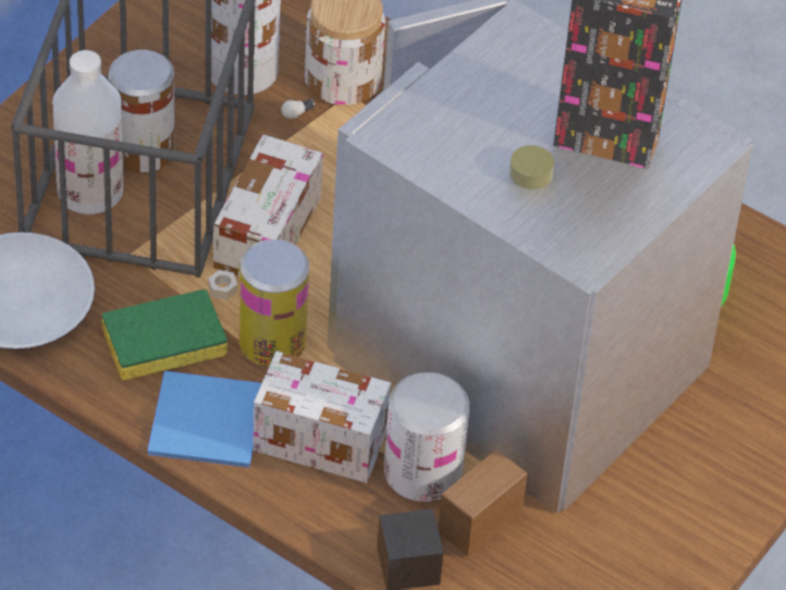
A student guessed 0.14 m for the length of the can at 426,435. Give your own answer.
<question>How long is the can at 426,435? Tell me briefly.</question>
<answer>I'd say 0.13 m.</answer>
